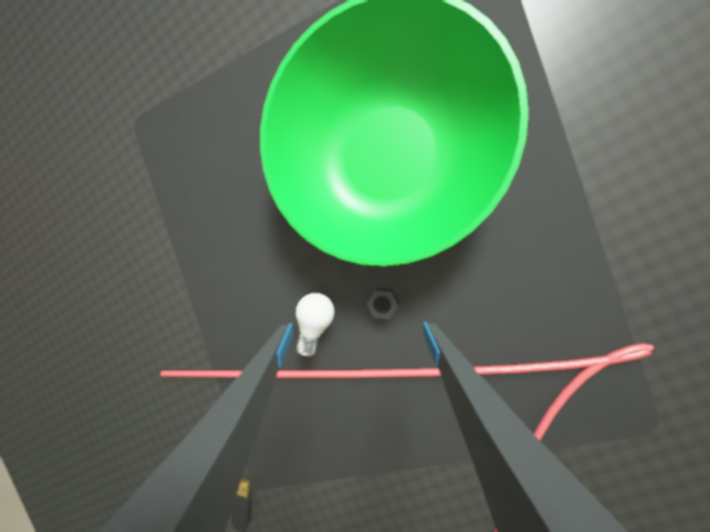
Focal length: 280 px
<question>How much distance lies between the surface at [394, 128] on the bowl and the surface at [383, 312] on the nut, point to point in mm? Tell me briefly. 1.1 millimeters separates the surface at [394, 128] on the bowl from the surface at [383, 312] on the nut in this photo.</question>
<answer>1.1 millimeters can't be right. It looks like about 127 millimeters.</answer>
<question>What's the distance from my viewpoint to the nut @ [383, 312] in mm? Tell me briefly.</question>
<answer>Roughly 202 millimeters from the viewpoint.</answer>
